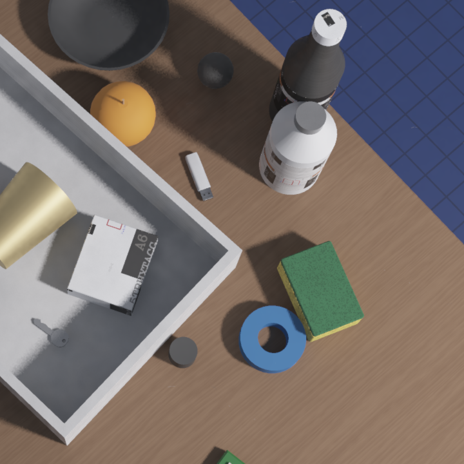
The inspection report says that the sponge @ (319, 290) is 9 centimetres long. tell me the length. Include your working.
Physical size ≈ 9.0 cm (given)
There's nothing to calculate: the length is 9.0 cm.
